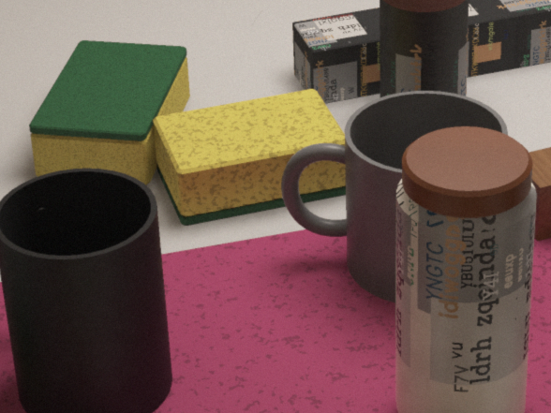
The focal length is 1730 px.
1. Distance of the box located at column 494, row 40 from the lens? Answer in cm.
117.1
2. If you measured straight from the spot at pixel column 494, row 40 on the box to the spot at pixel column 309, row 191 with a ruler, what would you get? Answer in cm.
20.1
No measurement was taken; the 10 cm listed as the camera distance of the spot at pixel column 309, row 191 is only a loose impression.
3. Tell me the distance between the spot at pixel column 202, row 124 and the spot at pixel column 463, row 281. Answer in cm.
30.4
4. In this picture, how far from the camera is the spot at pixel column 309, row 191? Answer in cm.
105.4
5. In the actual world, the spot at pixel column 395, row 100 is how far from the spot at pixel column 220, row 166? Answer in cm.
11.4
